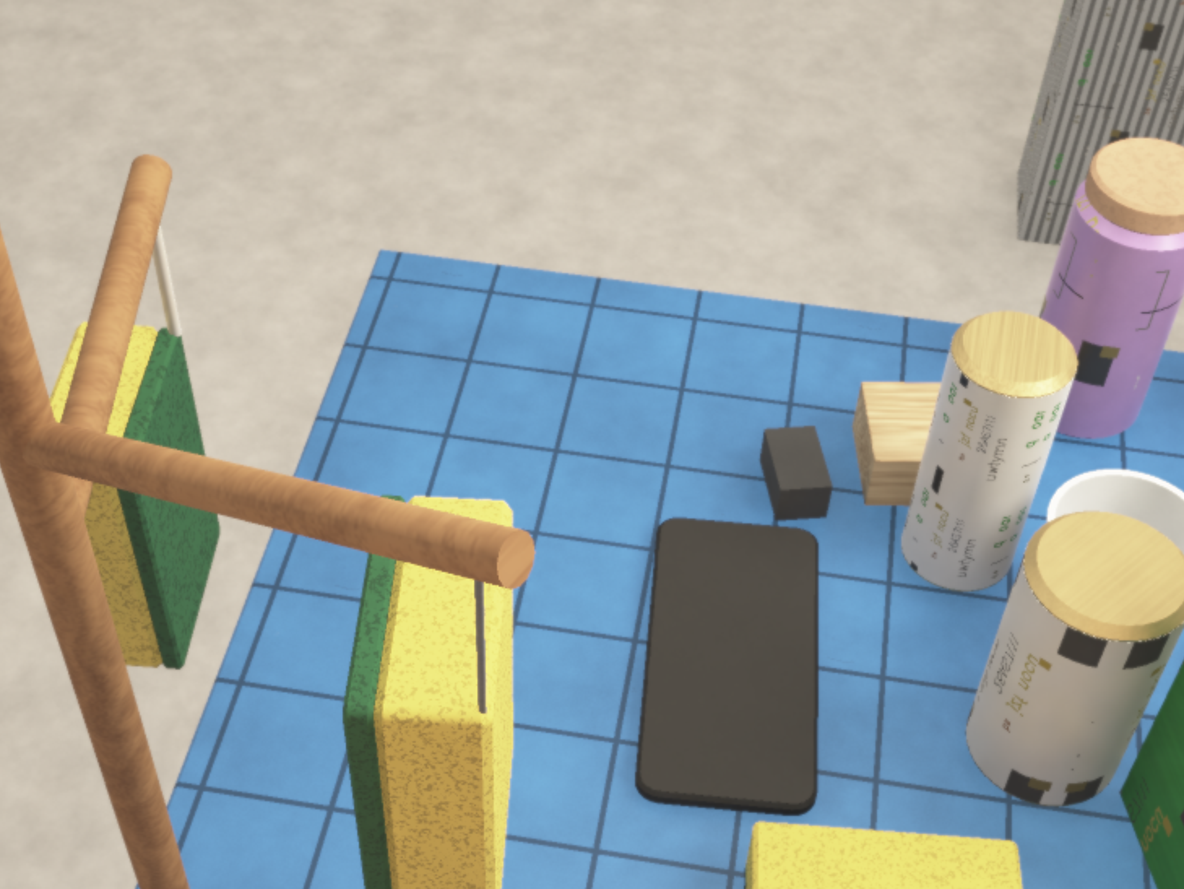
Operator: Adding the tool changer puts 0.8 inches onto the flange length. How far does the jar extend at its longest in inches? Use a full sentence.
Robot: The longest visible dimension of the jar is 5.9 inches.
